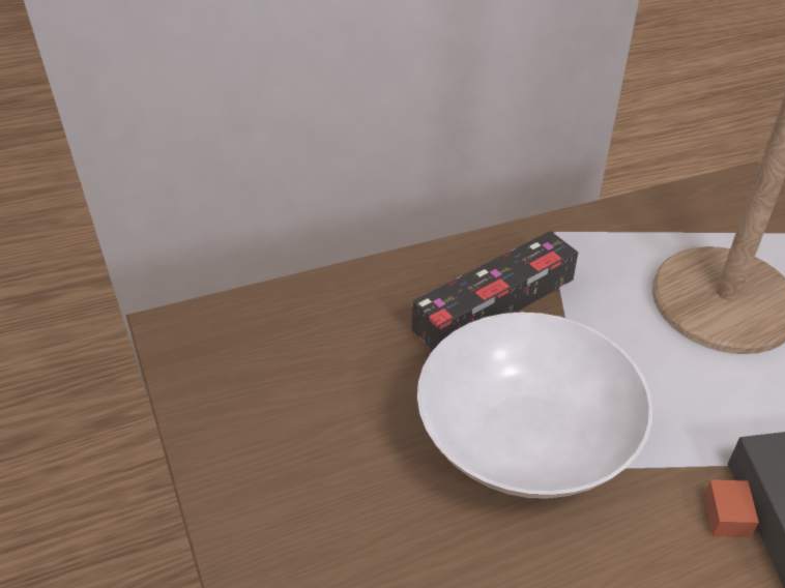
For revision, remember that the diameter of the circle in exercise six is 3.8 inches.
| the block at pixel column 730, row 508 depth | 26.8 inches |
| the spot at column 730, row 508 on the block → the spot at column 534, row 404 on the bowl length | 7.2 inches |
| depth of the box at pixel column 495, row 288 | 31.8 inches |
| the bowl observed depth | 29.9 inches |
